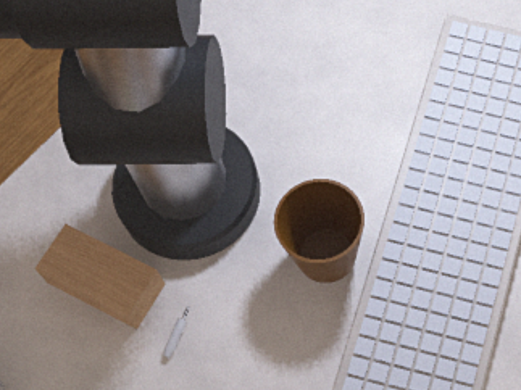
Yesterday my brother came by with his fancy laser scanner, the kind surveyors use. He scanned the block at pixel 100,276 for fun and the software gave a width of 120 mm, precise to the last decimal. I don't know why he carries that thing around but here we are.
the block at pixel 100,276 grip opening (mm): 120
